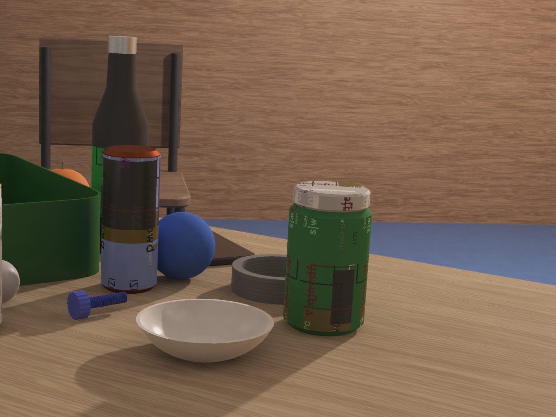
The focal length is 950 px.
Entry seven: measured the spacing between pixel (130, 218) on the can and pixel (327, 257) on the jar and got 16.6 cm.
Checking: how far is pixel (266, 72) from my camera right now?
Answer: 357.9 cm
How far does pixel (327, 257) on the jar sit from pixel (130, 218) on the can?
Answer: 16.6 cm
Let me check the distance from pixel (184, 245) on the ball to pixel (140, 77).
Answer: 167.3 cm
